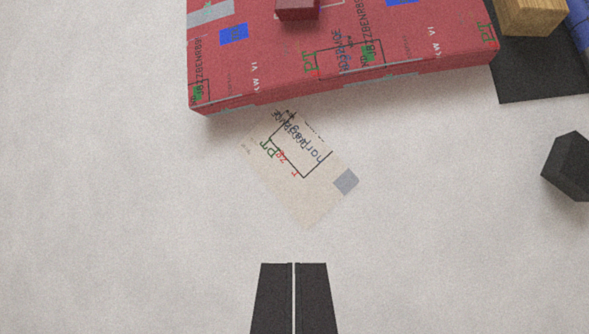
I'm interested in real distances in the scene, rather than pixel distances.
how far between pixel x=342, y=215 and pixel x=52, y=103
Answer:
Just about 36.4 cm.
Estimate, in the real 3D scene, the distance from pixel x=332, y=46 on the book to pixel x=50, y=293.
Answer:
About 41.1 cm.
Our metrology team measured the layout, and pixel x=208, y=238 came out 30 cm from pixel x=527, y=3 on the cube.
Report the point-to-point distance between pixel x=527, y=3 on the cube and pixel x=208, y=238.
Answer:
I get 30 cm.
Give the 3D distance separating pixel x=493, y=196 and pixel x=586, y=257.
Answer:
I get 10.3 cm.
